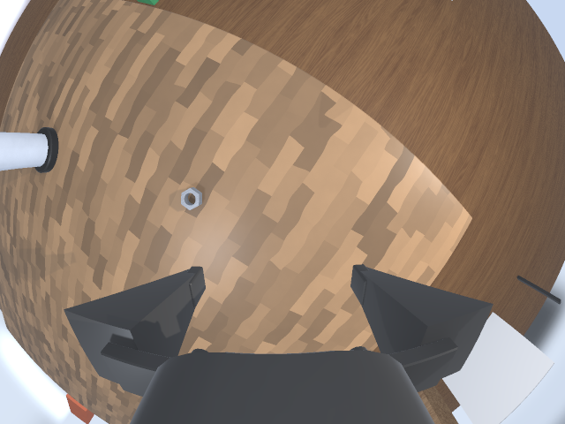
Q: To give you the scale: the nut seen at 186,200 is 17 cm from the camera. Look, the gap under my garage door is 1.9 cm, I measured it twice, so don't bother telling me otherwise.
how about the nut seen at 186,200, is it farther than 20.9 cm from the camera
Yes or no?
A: no
